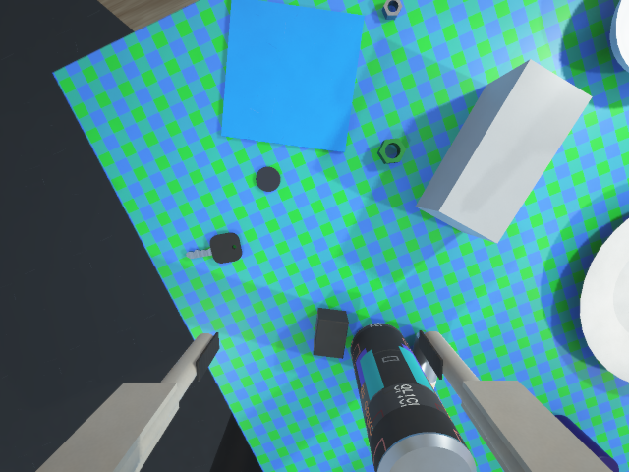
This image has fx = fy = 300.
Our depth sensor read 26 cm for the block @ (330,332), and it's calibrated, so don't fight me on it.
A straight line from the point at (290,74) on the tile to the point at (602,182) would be 29 cm long.
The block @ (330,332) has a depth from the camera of 26 cm.
